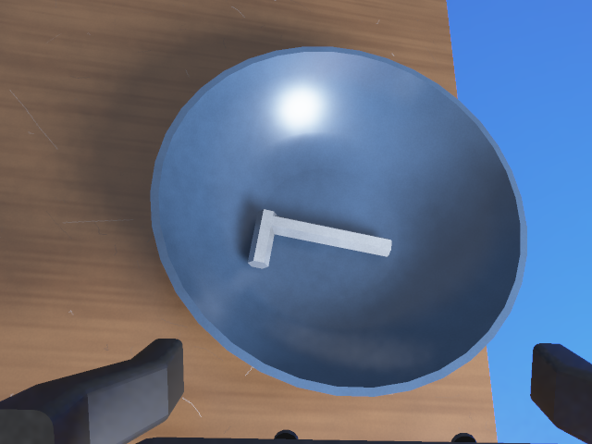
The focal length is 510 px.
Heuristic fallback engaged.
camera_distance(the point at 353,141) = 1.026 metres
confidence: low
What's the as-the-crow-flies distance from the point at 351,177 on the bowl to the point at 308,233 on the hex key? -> 0.043 metres
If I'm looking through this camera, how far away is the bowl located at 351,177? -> 0.251 metres
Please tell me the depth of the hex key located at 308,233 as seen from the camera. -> 0.225 metres
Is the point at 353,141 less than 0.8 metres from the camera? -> Yes
